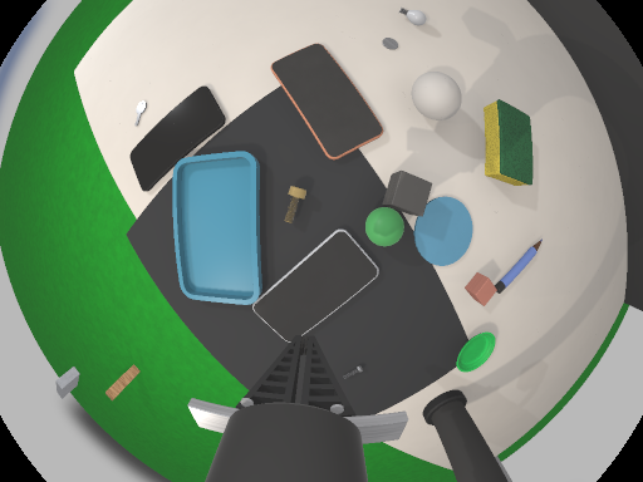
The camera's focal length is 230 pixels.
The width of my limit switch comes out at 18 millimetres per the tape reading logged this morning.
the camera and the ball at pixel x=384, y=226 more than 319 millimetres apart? no
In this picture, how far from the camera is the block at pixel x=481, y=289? I'd say 245 millimetres.
